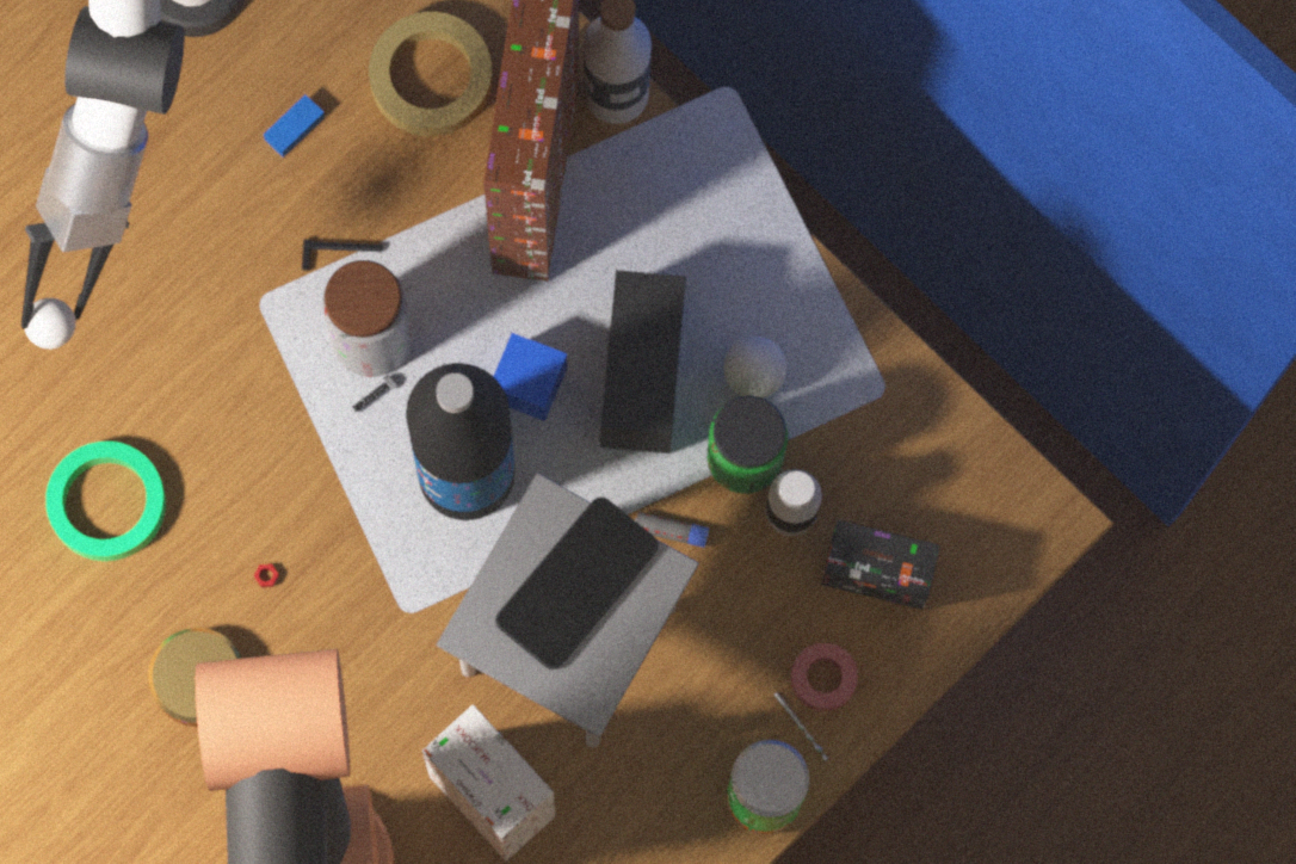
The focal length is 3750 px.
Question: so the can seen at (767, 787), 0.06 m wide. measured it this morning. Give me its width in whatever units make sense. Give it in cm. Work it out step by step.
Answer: True size = 6.0 cm (from the question)
Answer: 6.0 cm
